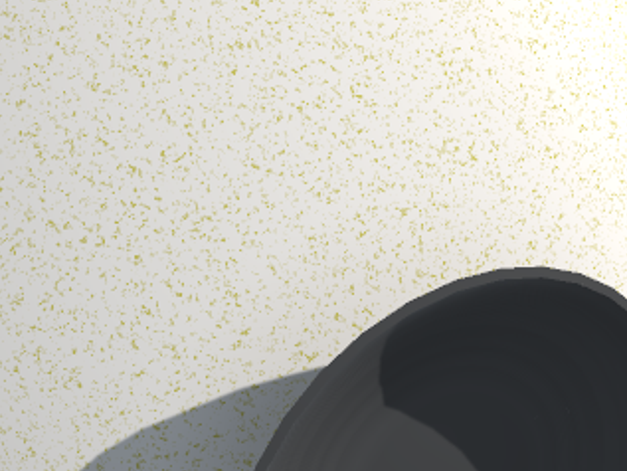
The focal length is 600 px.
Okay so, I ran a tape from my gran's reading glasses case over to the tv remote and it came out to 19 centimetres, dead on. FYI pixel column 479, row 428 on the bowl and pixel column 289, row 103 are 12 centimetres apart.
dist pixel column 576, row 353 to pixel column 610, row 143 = 7.8 centimetres
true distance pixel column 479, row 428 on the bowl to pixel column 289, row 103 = 12 centimetres
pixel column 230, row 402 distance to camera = 17.2 centimetres
